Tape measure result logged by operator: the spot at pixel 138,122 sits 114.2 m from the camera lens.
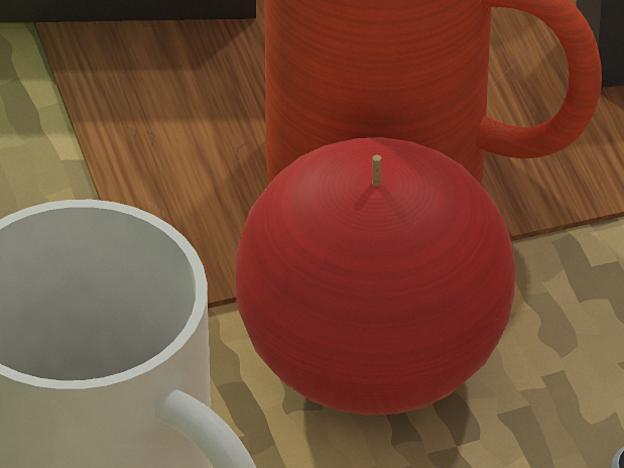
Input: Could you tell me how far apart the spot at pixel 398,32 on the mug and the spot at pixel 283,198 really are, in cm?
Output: about 6.2cm
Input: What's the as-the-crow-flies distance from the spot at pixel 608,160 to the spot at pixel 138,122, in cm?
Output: about 15.1cm
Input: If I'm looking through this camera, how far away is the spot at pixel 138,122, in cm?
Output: About 114.2cm, going by the photo. Is 114.2 m a typo?
